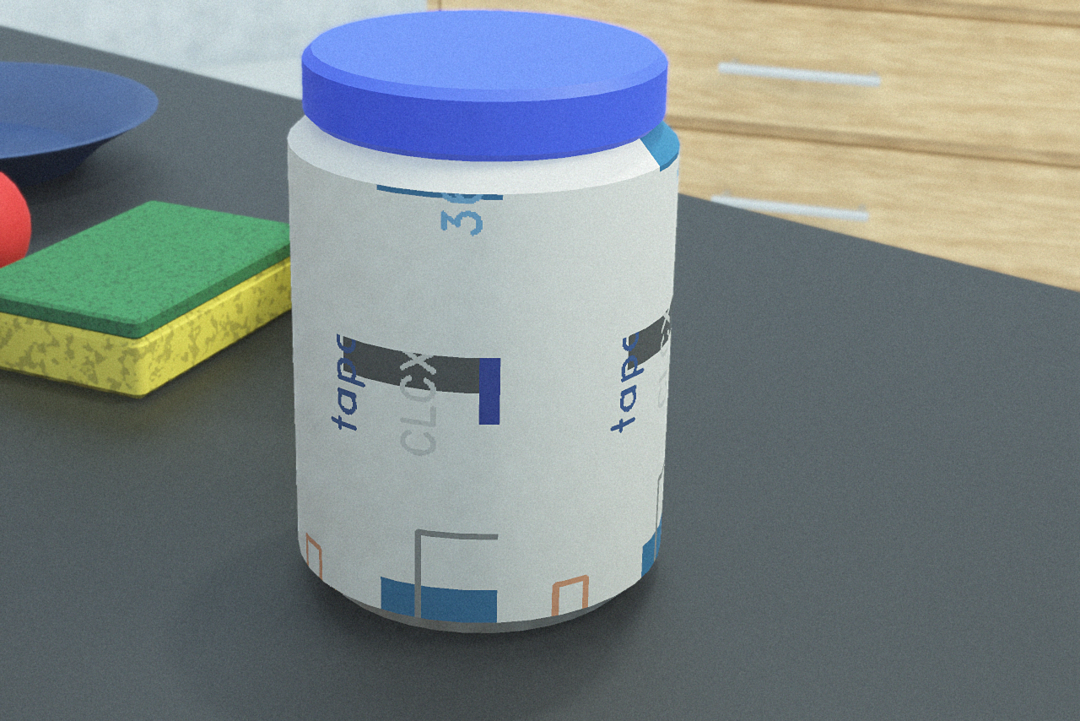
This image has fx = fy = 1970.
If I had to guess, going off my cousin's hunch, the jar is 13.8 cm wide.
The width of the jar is 8.3 cm.
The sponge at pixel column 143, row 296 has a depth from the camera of 56.1 cm.
